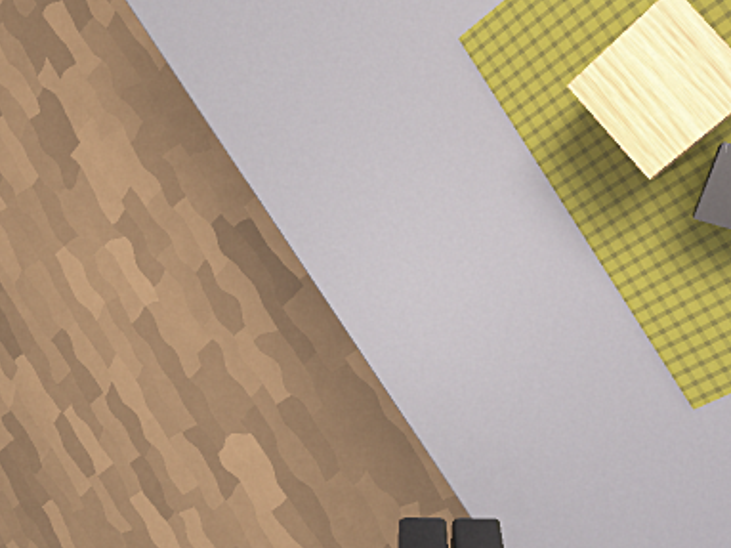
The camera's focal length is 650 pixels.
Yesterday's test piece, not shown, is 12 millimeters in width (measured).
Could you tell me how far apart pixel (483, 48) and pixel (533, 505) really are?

285 millimeters.

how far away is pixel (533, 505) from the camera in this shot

410 millimeters.

